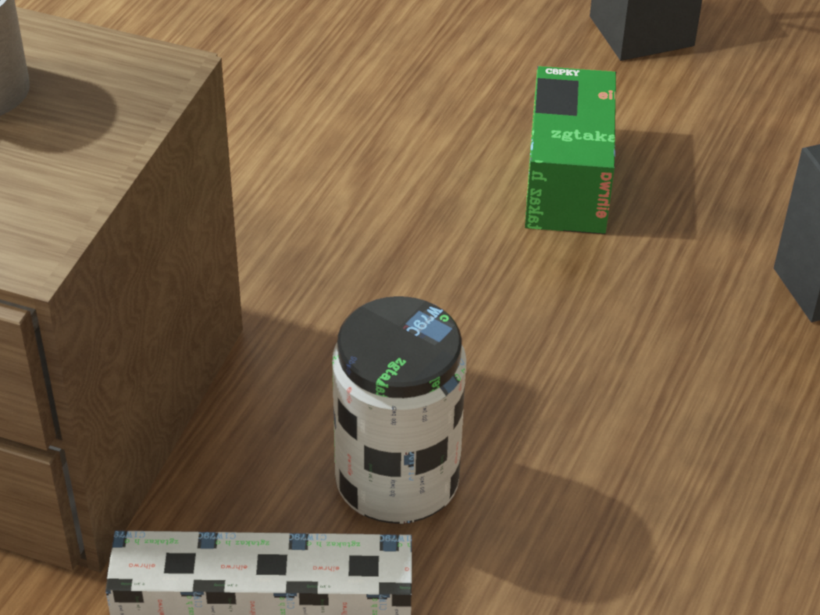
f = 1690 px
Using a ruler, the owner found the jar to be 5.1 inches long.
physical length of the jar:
5.1 inches
